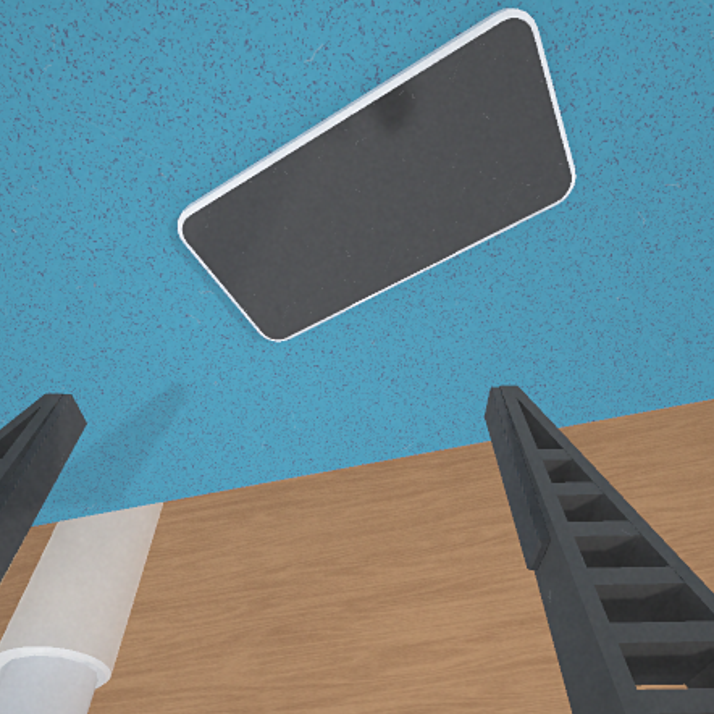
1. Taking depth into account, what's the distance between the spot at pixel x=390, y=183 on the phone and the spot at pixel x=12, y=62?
5.1 inches
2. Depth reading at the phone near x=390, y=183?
7.3 inches
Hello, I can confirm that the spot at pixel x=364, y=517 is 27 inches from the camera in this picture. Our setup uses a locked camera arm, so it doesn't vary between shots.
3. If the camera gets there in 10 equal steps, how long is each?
2.7 inches
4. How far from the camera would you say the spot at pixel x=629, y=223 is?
8.2 inches
